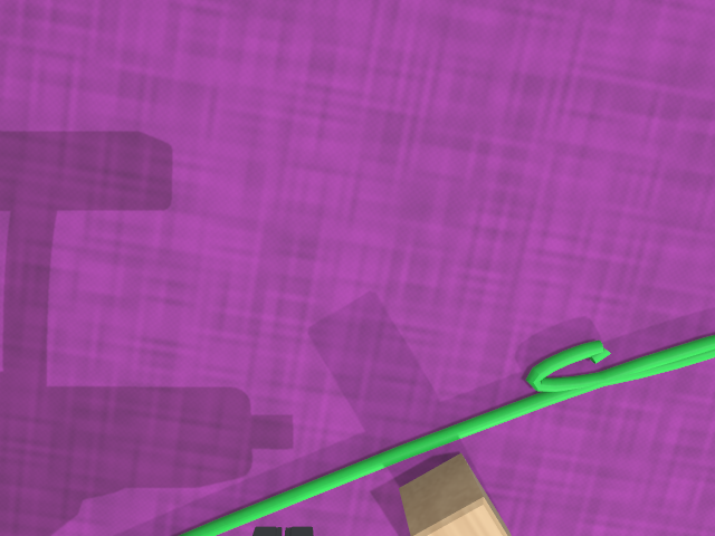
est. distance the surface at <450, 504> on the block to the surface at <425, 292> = 7.8 cm.
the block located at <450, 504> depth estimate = 20.2 cm.
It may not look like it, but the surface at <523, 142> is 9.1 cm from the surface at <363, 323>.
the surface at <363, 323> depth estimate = 21.7 cm.
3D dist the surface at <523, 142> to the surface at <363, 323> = 9.1 cm.
